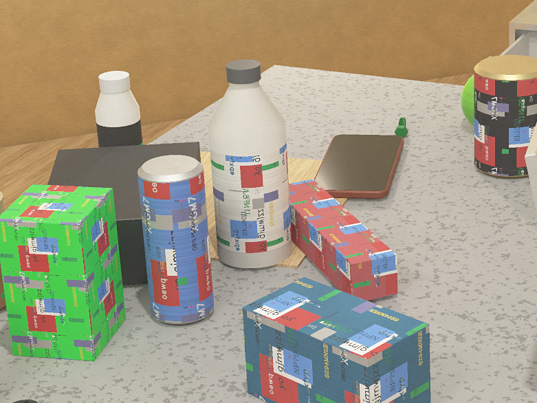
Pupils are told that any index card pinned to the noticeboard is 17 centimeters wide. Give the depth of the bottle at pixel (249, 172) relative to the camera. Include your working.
Real size ~ 6.7 cm
Opposite edges: (211, 166), (287, 161)
Size in pixels = sqrt((287 - 211)**2 + (166 - 161)**2) = 76 px
Focal length ~ 1500 px
Depth = focal length * real size / size in pixels = 1500 * 6.7 / 76 = 132.2 cm
